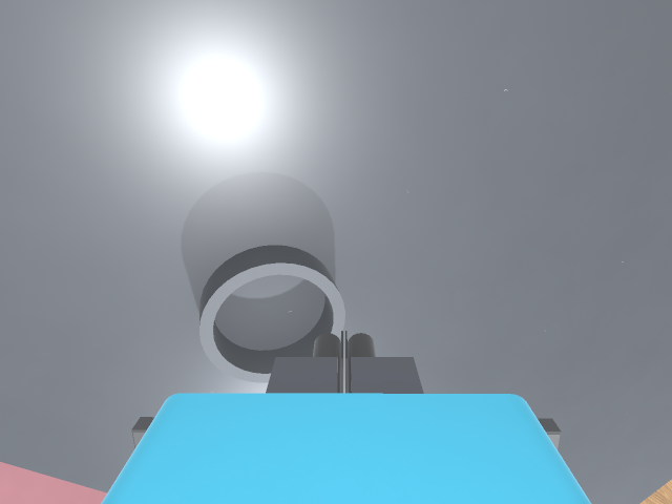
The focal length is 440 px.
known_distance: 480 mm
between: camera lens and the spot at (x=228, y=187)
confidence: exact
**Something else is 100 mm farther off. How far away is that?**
580 mm

